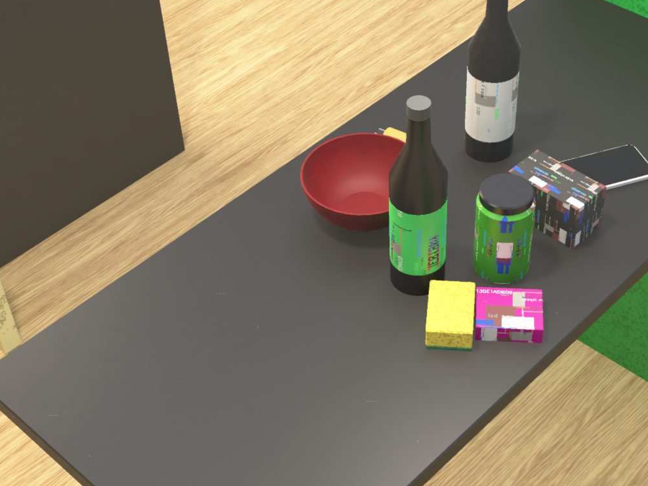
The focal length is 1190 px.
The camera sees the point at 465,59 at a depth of 202cm.
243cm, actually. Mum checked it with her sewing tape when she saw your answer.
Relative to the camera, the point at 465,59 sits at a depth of 243cm.
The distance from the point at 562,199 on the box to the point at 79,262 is 198cm.
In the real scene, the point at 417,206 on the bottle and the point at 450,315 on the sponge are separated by 18cm, point to point.
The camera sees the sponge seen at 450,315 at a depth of 186cm.
